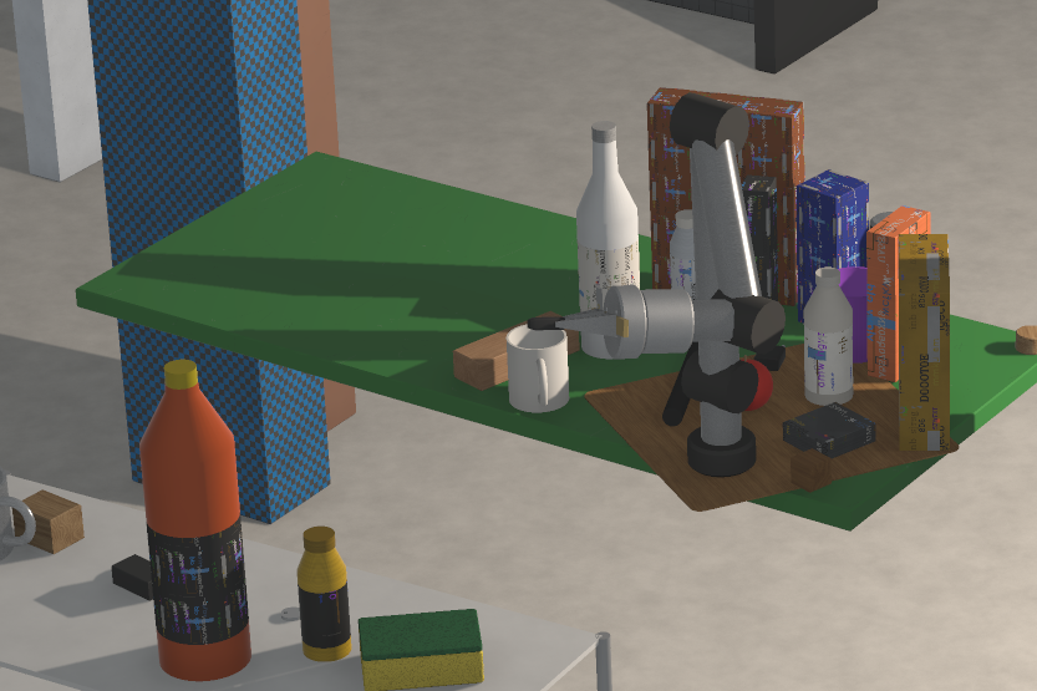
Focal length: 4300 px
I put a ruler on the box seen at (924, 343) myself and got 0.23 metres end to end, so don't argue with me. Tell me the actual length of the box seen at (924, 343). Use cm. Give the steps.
Real size ≈ 23.0 cm (as stated)
There's nothing to calculate: the length is 23.0 cm.
